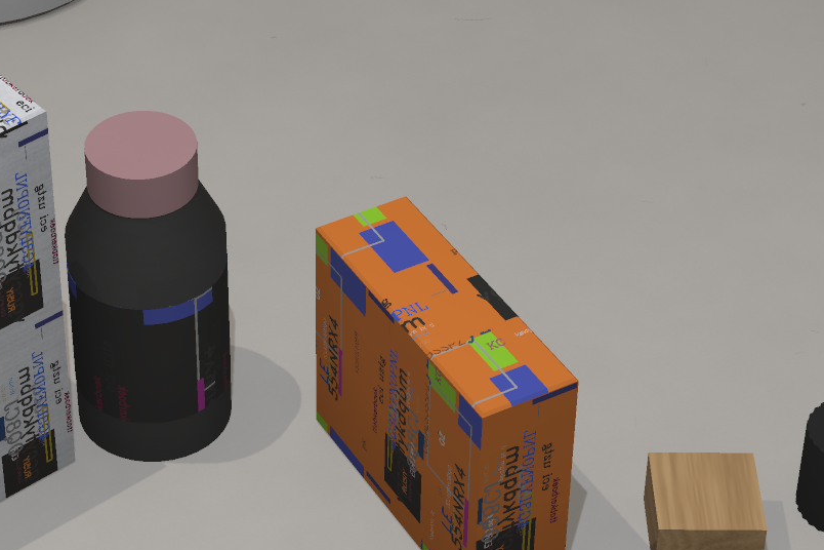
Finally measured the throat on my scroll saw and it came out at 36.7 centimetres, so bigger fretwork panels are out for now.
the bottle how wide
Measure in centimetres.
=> 4.3 centimetres
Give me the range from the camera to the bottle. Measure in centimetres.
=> 71.5 centimetres
